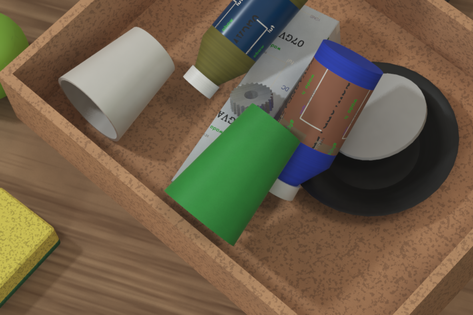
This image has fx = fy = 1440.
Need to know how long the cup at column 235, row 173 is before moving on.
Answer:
The true length of the cup at column 235, row 173, not its pixel size, is 0.098 metres.
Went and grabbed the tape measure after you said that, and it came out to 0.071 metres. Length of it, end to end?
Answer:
The true length of the cup at column 235, row 173, not its pixel size, is 0.071 metres.
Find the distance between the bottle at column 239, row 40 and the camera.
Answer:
The bottle at column 239, row 40 has a depth from the camera of 0.877 metres.
